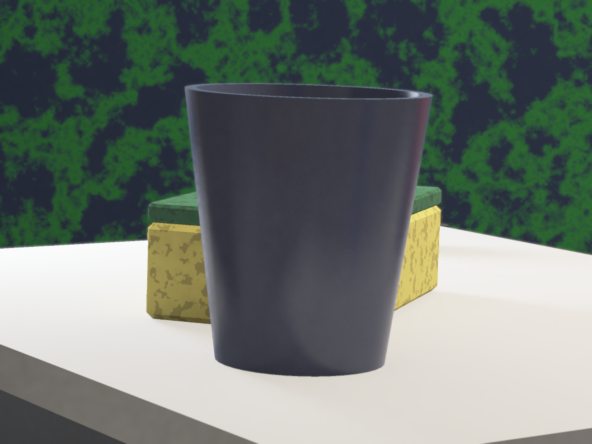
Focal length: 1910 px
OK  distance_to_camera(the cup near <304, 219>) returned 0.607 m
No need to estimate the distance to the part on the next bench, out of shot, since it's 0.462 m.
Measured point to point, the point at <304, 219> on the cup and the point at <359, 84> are 4.599 m apart.
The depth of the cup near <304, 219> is 0.607 m.
